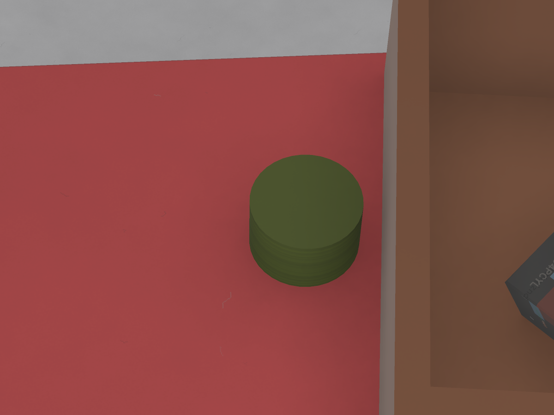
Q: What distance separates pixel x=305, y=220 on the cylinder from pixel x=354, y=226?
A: Roughly 0.7 inches in a straight line.
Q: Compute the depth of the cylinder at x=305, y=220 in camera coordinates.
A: It's 24.1 inches away.
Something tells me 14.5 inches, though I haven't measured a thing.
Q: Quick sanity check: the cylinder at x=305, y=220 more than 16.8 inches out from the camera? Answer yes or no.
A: Yes.
